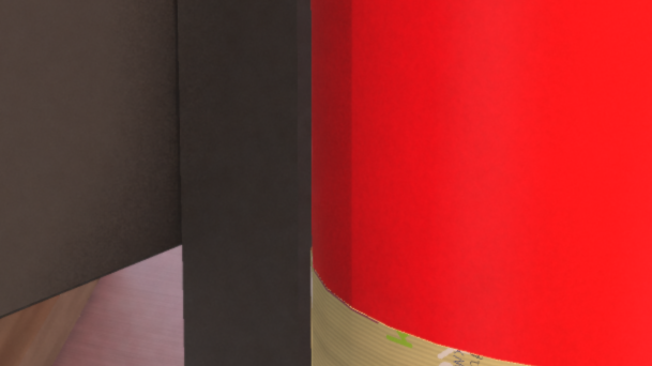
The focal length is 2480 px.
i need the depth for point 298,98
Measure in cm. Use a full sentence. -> The z-distance from the camera to point 298,98 is 41.4 cm.
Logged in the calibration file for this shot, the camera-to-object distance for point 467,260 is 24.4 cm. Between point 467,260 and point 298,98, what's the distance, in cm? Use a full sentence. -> In the real scene, point 467,260 and point 298,98 are separated by 14 cm, point to point.
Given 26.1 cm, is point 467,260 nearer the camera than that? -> Yes
